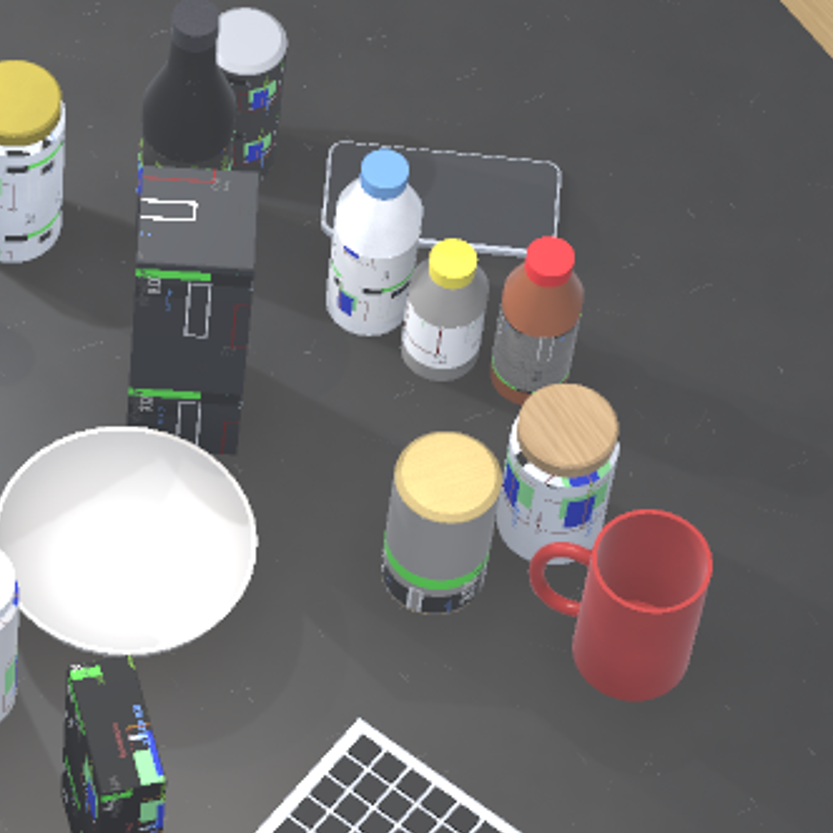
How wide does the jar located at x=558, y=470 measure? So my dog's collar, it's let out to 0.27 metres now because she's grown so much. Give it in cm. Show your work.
Depth ≈ 325.2 cm
Opposite edges: (507, 462), (610, 485)
Size in pixels = √((610 − 507)² + (485 − 462)²) = 106 px
Focal length ≈ 5240 px
Real size = depth × size in pixels ÷ focal length = 325.2 × 106 ÷ 5240 = 6.6 cm
